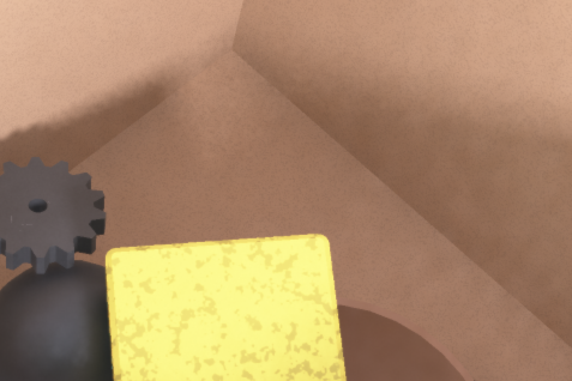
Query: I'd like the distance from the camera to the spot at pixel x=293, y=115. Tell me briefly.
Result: Roughly 60.4 centimetres.
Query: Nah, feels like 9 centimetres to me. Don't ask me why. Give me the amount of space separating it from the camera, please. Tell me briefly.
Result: 60.4 centimetres from the camera.
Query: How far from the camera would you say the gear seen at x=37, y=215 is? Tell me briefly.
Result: 46.1 centimetres or so.
